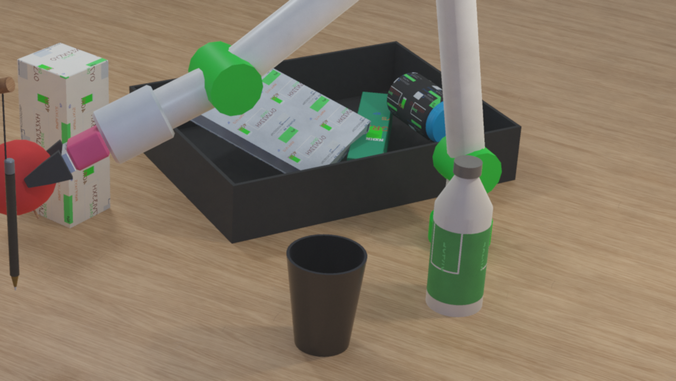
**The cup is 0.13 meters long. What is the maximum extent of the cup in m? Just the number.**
0.13

